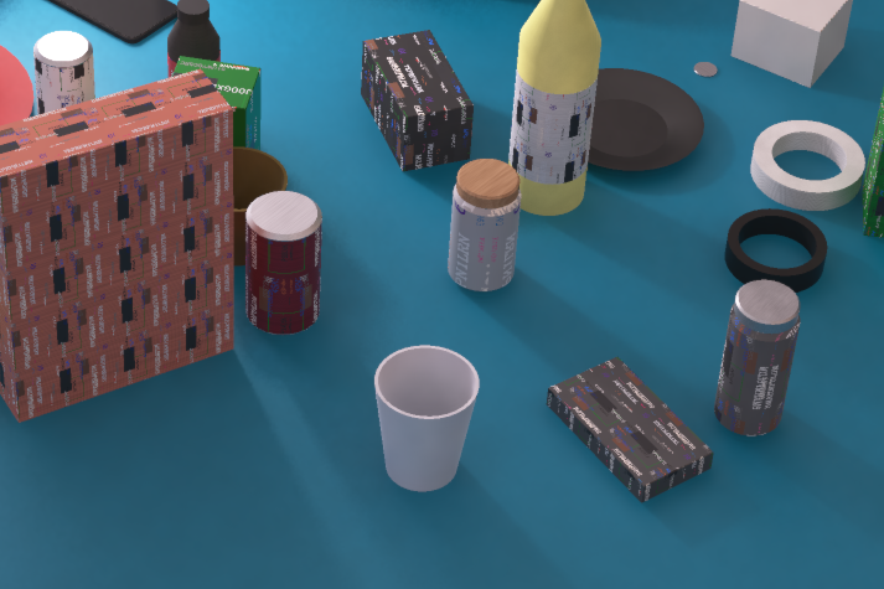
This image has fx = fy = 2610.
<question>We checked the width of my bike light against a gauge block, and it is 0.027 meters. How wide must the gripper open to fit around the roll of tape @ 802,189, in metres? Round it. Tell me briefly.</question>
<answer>Around 0.1 meters across.</answer>
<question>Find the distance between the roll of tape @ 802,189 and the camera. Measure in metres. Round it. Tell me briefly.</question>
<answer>Its depth is about 2.6 meters.</answer>
